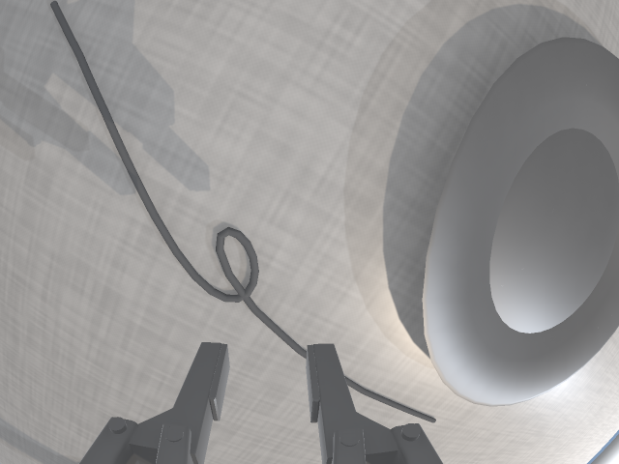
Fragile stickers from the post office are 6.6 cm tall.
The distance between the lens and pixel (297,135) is 14.3 cm.
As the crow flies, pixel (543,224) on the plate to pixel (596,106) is 8.9 cm.
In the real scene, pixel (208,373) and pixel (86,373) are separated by 16.1 cm, point to point.
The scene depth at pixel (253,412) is 19.1 cm.
